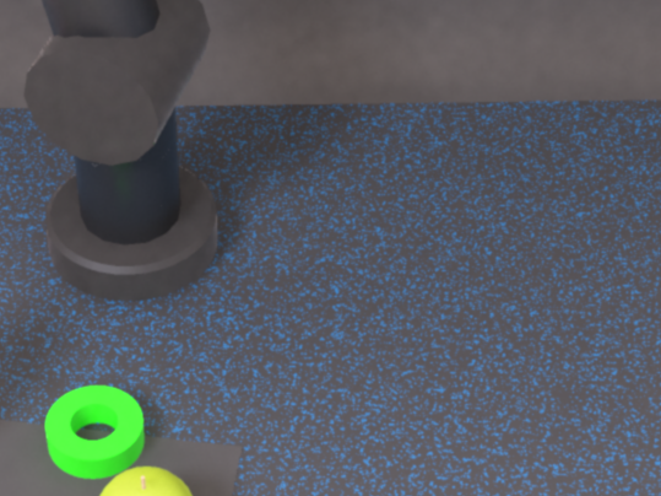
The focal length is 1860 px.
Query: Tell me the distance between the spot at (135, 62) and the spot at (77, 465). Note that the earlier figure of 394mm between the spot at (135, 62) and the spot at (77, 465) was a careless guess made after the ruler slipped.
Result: My estimate is 264mm.
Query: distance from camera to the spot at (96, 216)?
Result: Around 1311mm.
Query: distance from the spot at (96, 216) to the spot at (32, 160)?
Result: I'd say 149mm.
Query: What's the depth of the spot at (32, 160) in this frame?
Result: About 1437mm.
